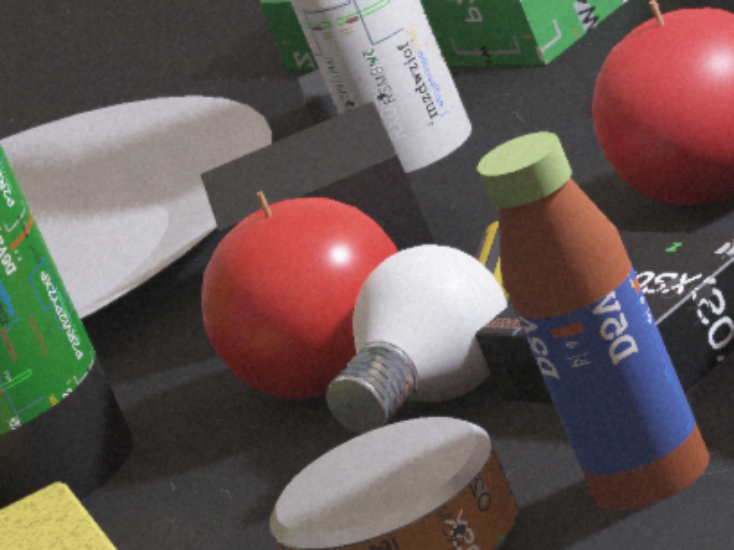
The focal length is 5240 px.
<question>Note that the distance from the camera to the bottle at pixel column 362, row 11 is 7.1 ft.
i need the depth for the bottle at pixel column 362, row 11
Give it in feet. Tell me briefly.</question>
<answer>That's 7.1 ft.</answer>
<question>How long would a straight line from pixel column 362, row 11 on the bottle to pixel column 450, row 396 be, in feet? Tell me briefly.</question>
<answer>0.9 ft</answer>
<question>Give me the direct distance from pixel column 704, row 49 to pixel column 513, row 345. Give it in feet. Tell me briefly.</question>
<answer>It comes to 0.5 ft.</answer>
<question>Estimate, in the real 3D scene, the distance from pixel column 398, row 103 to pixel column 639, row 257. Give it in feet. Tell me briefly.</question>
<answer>0.9 ft</answer>
